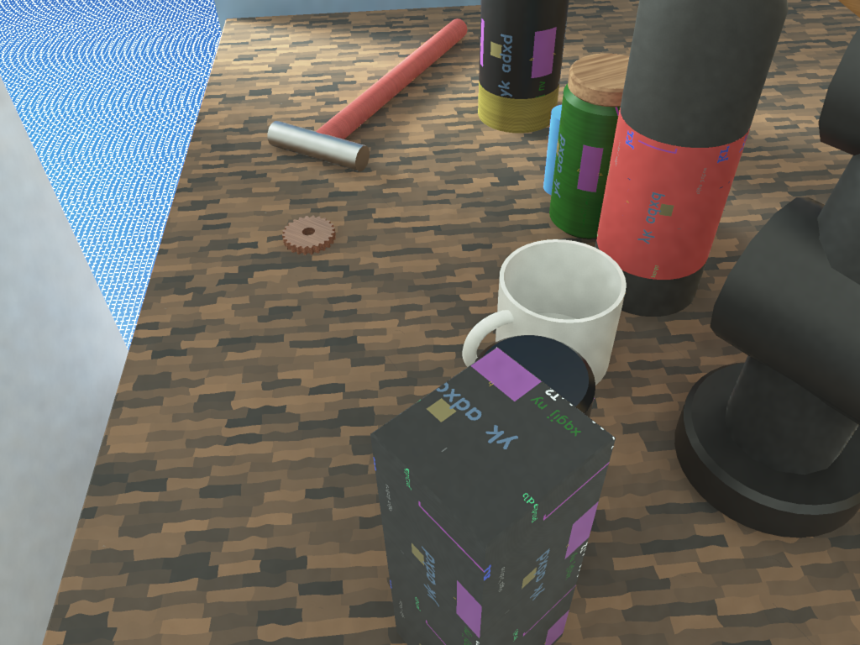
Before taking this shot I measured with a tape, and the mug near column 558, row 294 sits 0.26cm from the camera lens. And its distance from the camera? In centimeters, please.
Roughly 56.6cm. The 0.26cm figure must have the wrong number or unit.

